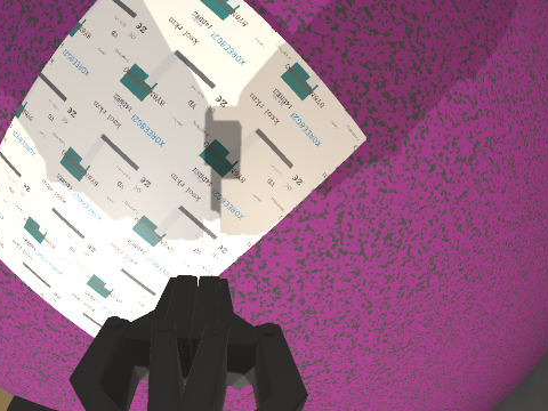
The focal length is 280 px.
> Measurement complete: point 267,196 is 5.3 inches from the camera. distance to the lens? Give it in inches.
5.3 inches
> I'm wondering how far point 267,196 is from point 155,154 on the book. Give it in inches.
2.2 inches
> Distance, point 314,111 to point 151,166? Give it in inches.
3.2 inches
